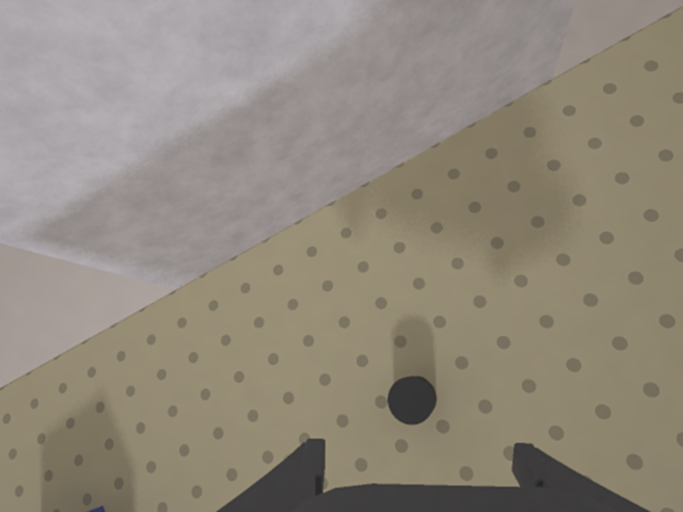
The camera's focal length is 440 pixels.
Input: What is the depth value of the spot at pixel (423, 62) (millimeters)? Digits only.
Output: 733
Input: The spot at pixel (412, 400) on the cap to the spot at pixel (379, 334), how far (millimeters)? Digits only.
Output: 46
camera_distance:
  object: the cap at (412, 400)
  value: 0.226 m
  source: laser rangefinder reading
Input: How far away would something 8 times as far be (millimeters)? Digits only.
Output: 1808
